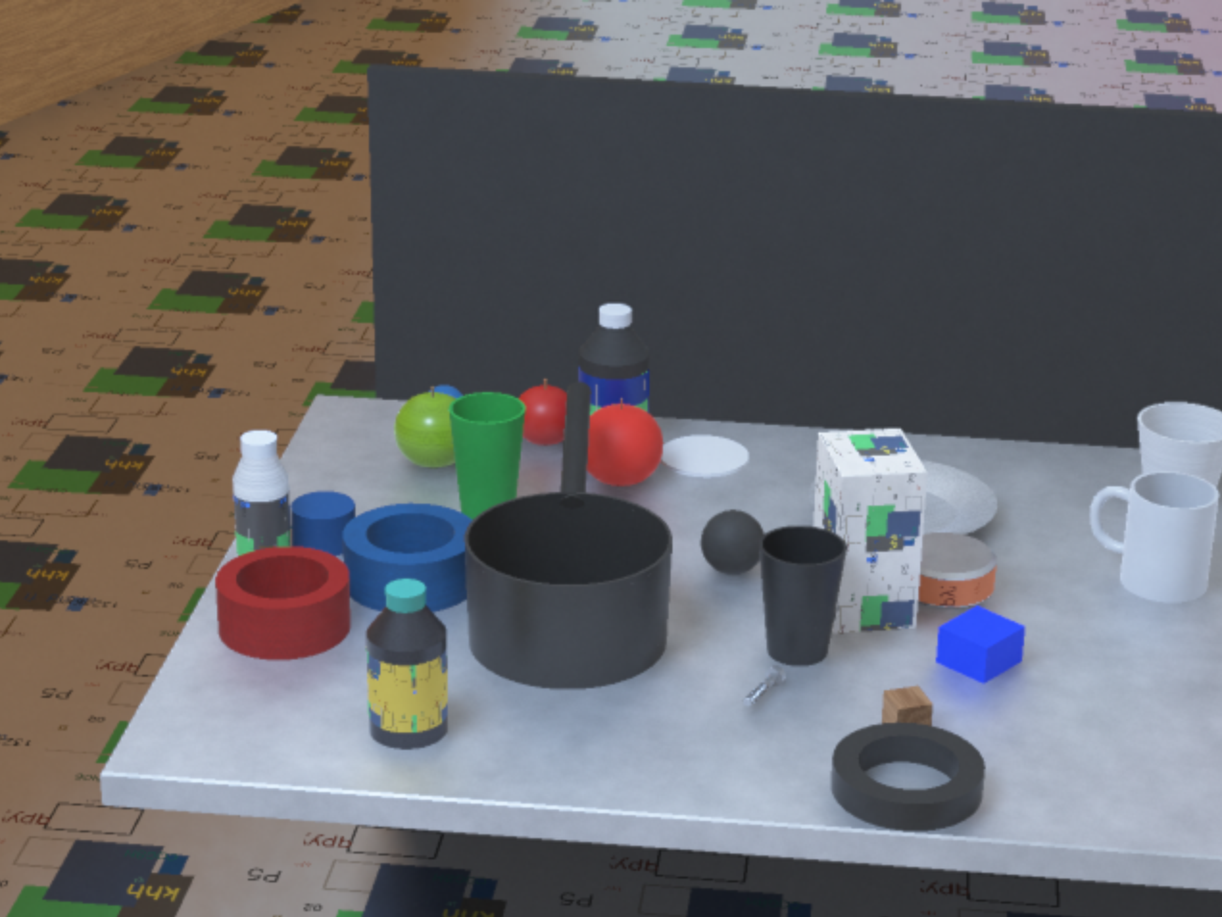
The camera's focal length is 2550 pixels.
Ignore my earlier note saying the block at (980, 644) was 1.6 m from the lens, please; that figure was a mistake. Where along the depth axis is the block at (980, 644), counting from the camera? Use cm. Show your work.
Real size ≈ 7.3 cm
Opposite edges: (940, 627), (1020, 661)
Apparent size = √((1020 − 940)² + (661 − 627)²) = 87 px
Distance = focal length × real size ÷ apparent size = 2550 × 7.3 ÷ 87 = 214.0 cm
